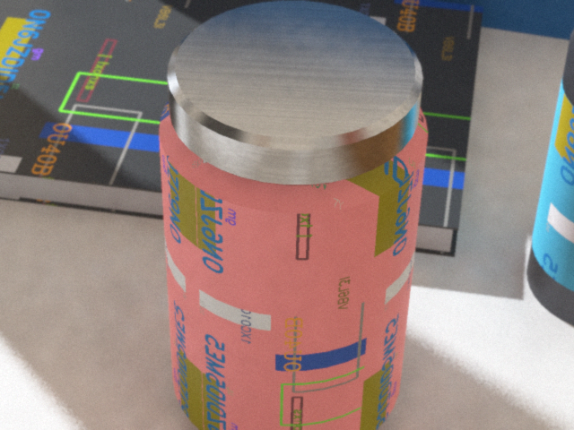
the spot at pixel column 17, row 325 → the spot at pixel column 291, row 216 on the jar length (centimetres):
14.9
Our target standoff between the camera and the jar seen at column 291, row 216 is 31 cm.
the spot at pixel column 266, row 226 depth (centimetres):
33.9
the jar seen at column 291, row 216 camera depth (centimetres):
33.6
